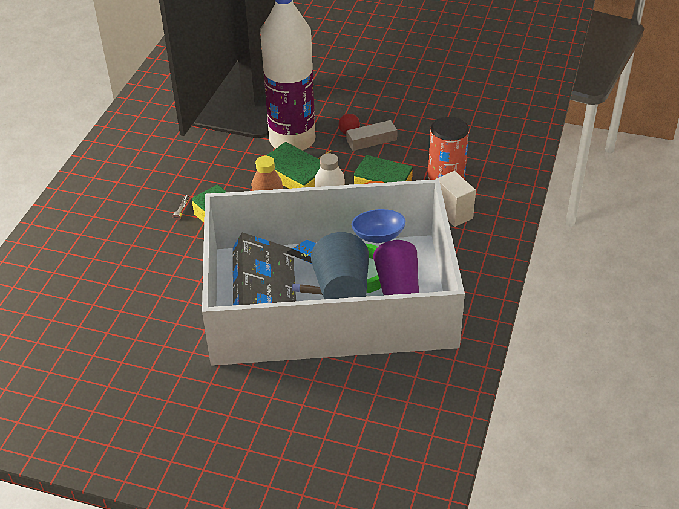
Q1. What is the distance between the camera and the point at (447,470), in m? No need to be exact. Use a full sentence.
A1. Measured from the camera, the point at (447,470) is 1.4 m away.

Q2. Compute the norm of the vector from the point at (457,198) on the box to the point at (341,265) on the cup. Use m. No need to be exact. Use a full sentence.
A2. A string stretched from the point at (457,198) on the box to the point at (341,265) on the cup would measure 0.3 m.

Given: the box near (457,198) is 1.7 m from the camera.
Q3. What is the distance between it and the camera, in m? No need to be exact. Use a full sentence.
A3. The depth of the box near (457,198) is 1.7 m.

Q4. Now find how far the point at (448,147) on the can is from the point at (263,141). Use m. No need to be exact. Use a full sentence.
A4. The straight-line distance between the point at (448,147) on the can and the point at (263,141) is 0.4 m.

